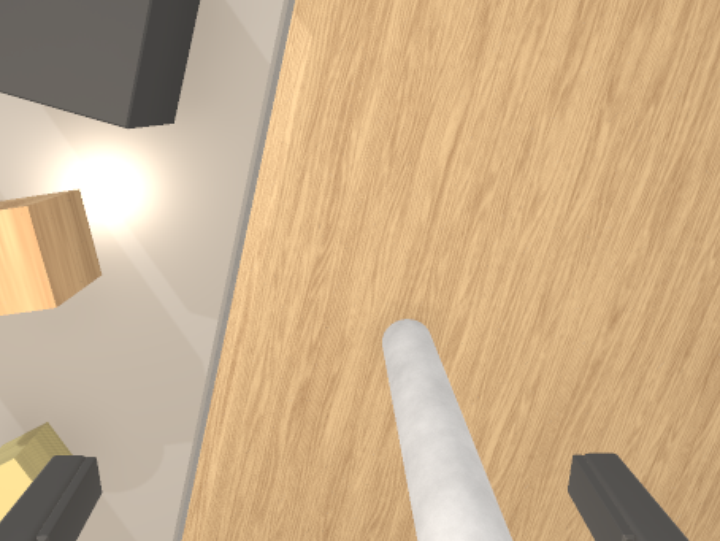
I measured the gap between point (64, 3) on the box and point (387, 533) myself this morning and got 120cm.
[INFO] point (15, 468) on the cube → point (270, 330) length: 73.9cm.
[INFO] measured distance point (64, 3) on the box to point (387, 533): 120cm.
